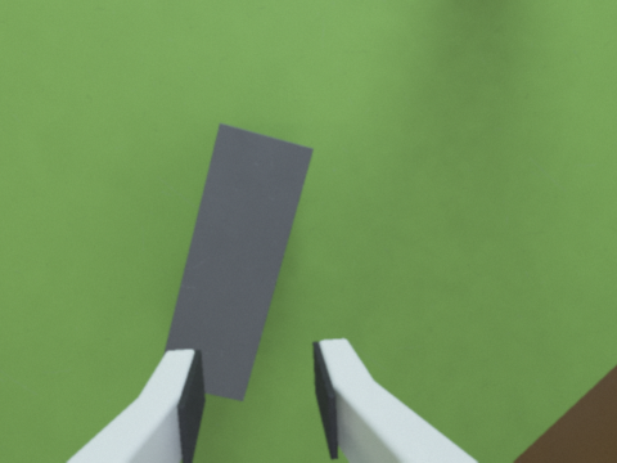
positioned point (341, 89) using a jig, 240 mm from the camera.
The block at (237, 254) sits 192 mm from the camera.
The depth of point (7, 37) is 217 mm.
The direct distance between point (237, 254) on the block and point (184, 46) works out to 107 mm.
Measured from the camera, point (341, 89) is 240 mm away.
